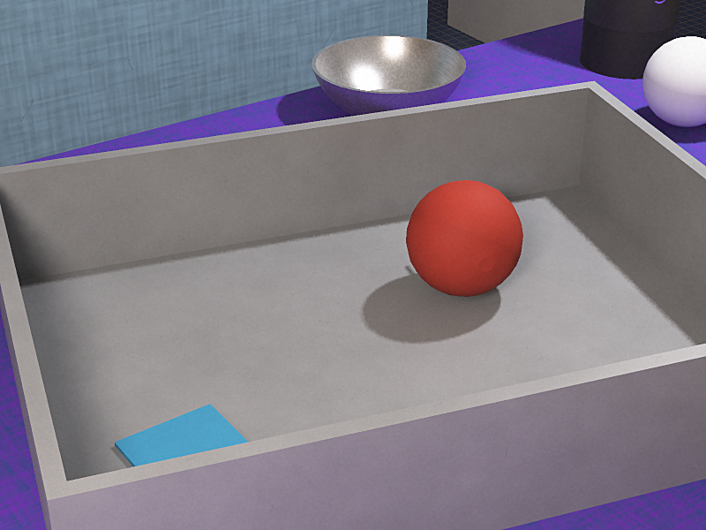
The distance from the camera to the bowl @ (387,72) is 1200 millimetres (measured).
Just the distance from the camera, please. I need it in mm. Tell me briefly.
It's 1200 millimeters away.

